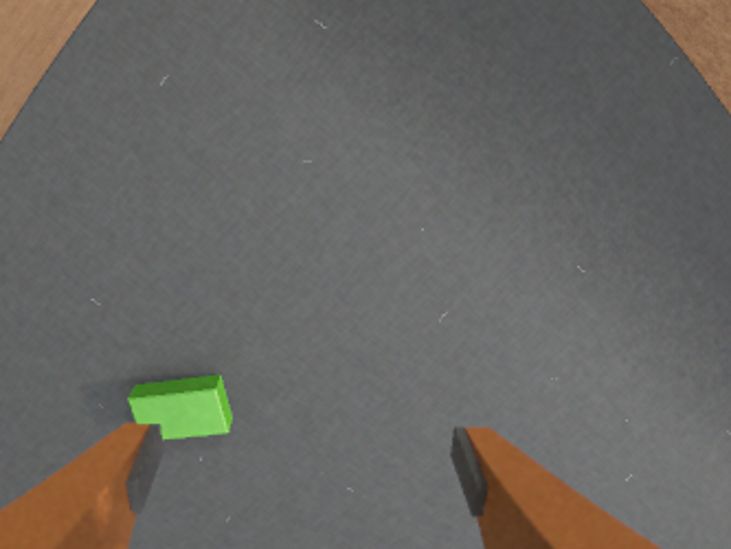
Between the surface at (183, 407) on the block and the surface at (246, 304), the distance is 2.7 inches.
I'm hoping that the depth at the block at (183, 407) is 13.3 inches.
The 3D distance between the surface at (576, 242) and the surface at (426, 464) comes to 6.4 inches.
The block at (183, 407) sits 12.7 inches from the camera.
